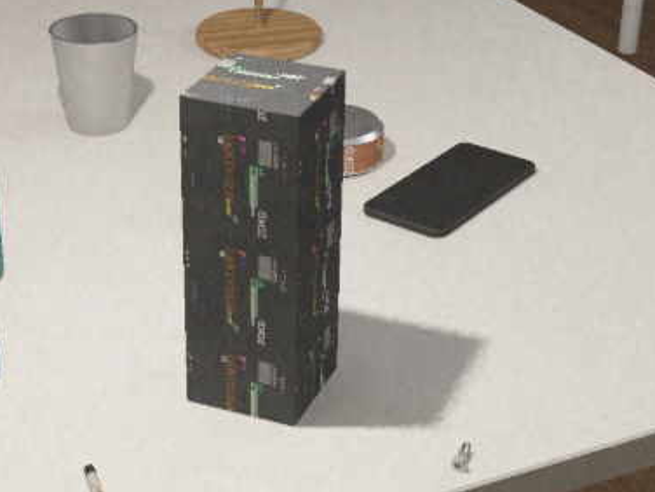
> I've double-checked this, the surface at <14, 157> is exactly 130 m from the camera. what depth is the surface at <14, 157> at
Roughly 133.2cm. The 130 m figure must have the wrong number or unit.
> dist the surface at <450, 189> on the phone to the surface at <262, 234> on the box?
roughly 37.5cm
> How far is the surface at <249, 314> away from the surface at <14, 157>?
roughly 44.7cm
